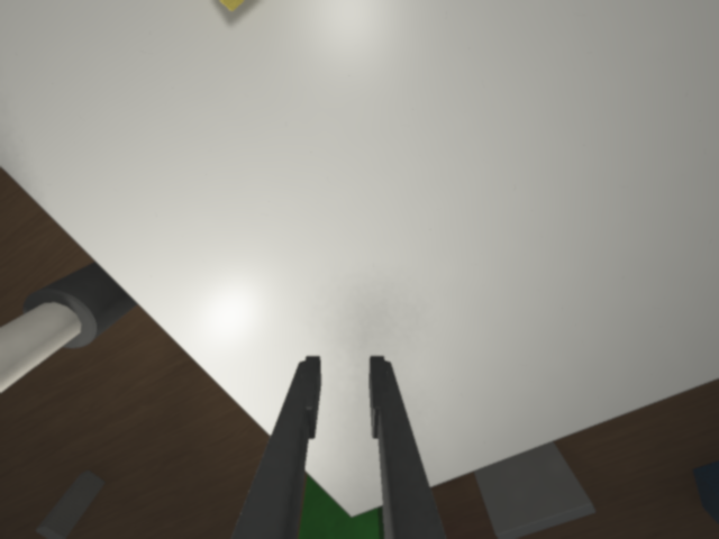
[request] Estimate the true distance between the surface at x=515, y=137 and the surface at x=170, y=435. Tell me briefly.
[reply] About 2227 mm apart.
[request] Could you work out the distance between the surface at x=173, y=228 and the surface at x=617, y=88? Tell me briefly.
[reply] It's about 518 mm.
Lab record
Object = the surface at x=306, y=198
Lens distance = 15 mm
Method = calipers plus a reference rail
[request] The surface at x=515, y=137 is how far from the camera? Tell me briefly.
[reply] Roughly 355 mm.
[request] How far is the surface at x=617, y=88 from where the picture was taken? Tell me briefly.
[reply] Maybe 337 mm.
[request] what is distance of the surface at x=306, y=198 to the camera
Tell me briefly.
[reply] About 379 mm, going by the photo. Is 15 mm a typo?
